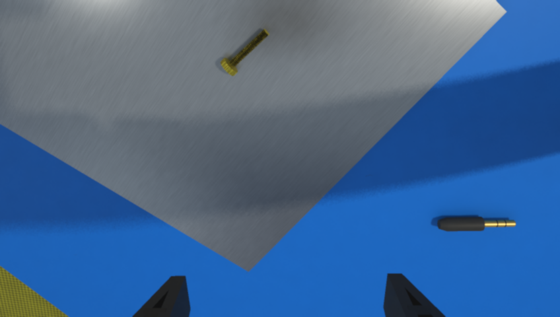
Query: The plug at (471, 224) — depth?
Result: 374 mm
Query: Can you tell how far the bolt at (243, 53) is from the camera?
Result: 306 mm
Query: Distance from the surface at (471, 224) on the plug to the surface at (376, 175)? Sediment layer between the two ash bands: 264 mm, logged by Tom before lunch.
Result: 99 mm
